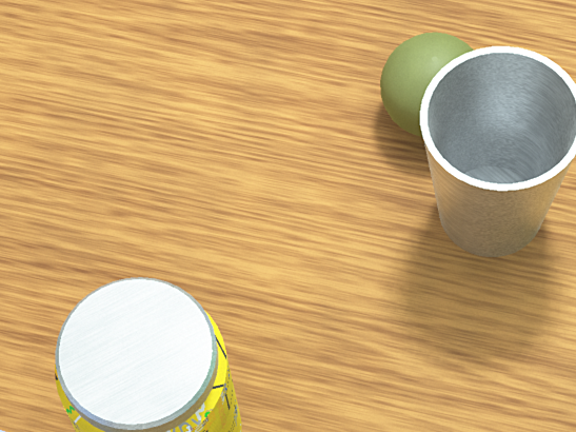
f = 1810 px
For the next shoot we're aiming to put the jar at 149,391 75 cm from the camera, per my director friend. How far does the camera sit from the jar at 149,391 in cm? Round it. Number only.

82

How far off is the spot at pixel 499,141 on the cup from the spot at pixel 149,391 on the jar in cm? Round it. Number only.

26

